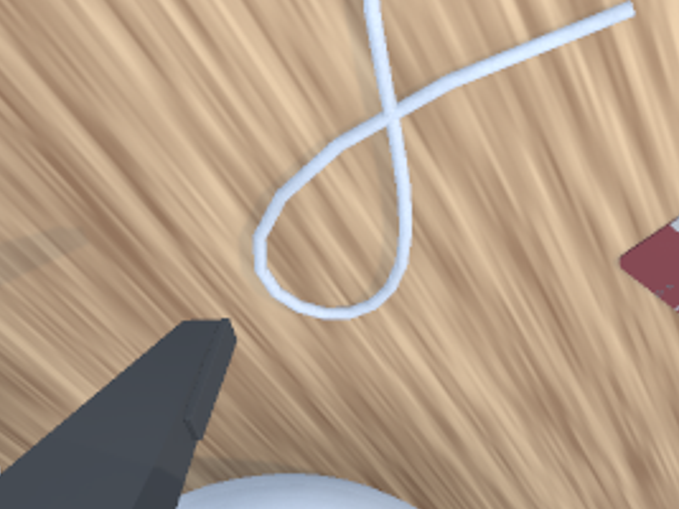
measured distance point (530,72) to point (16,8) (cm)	10.1
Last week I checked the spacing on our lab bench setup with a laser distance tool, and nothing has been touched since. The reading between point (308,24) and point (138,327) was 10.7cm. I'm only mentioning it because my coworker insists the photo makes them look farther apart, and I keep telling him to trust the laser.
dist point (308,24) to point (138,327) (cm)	10.7
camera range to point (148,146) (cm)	19.6
